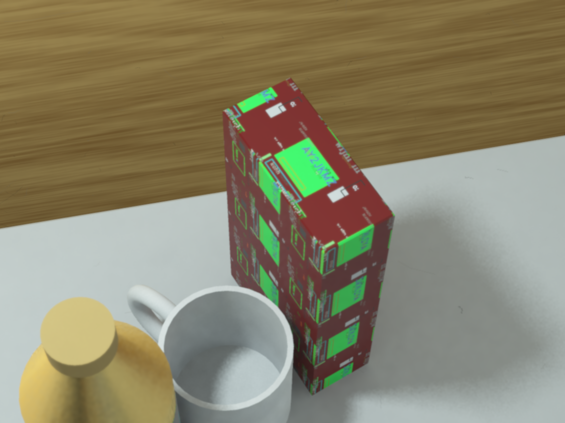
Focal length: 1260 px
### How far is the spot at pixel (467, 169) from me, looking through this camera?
Depth: 78.8 centimeters.

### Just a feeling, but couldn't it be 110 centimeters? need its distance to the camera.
78.8 centimeters.

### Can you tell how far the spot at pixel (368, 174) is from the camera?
78.6 centimeters.

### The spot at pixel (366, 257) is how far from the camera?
The depth is 59.3 centimeters.

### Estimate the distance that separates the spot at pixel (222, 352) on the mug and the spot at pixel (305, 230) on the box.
Approximately 17.4 centimeters.

